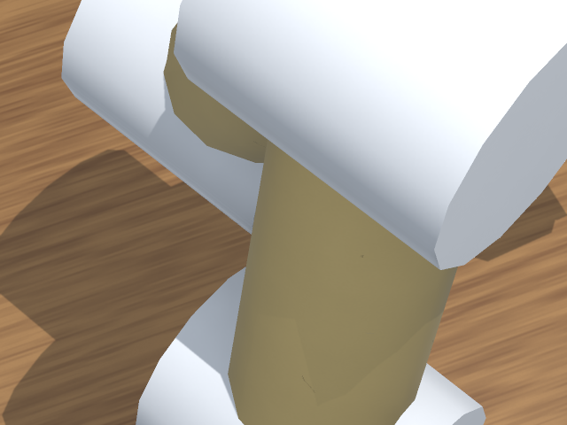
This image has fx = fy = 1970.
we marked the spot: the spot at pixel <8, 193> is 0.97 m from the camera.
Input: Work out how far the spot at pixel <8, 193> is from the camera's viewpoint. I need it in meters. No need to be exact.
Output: The depth of the spot at pixel <8, 193> is 0.97 m.
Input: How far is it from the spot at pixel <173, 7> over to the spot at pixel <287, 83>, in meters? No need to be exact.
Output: The direct distance between the spot at pixel <173, 7> and the spot at pixel <287, 83> works out to 0.17 m.
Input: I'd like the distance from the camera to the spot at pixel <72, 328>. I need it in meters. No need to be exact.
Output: The depth of the spot at pixel <72, 328> is 0.93 m.
